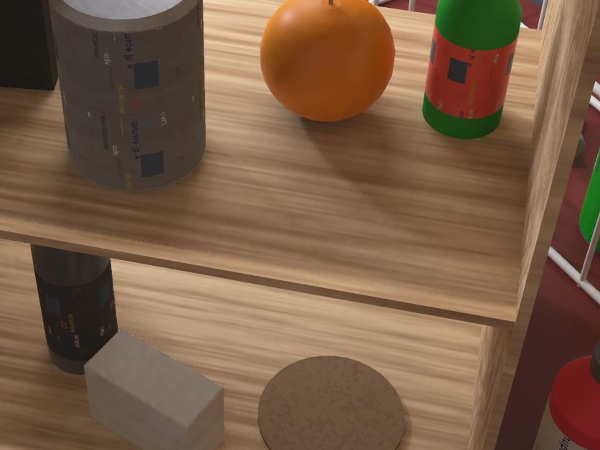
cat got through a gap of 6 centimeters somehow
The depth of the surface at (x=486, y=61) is 61.8 centimeters.
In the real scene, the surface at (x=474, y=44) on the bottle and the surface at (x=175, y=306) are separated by 32.9 centimeters, point to point.
